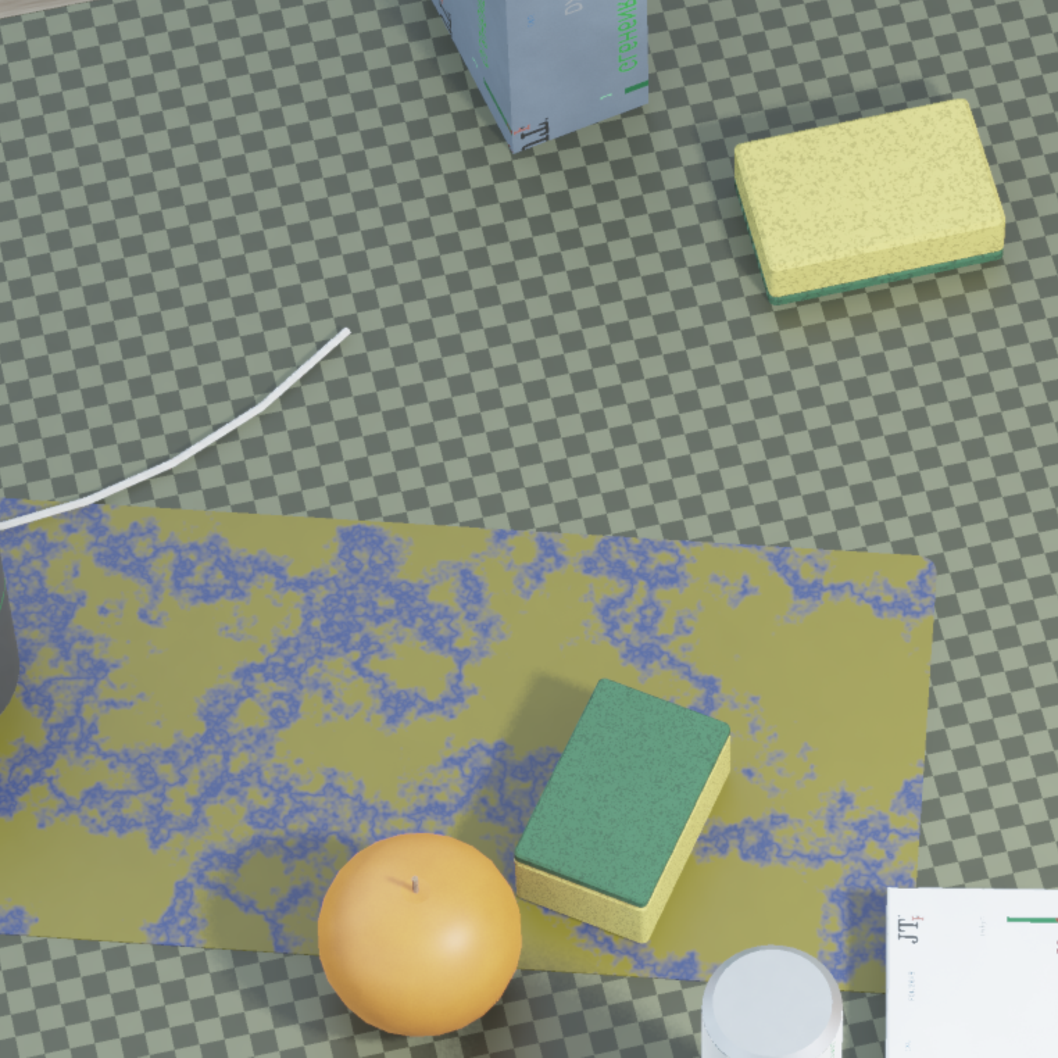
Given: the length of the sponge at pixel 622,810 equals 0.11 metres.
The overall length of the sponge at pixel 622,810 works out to 0.11 metres.
